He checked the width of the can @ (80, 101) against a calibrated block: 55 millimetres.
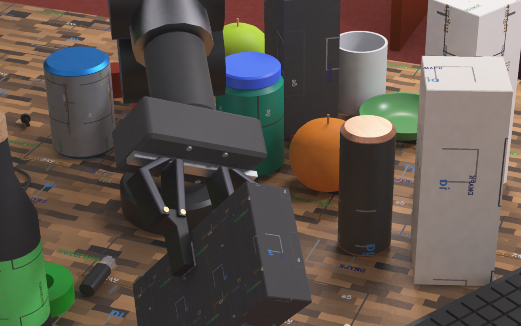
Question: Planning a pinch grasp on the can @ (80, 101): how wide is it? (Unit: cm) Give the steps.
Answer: Actual span = 5.5 cm (your figure)
No estimate is needed, so the answer is 5.5 cm.
